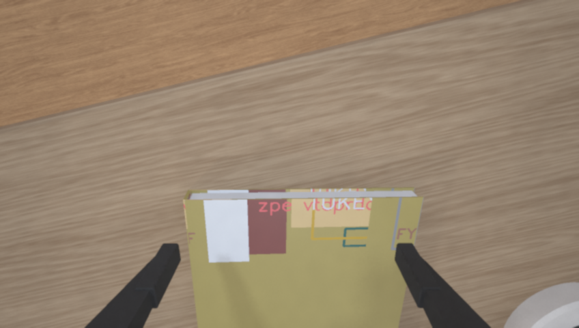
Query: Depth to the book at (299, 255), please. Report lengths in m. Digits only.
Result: 0.21
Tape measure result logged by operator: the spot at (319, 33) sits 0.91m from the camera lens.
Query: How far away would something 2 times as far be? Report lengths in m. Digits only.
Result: 1.82
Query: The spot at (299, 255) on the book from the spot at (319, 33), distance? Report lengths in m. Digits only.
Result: 0.83
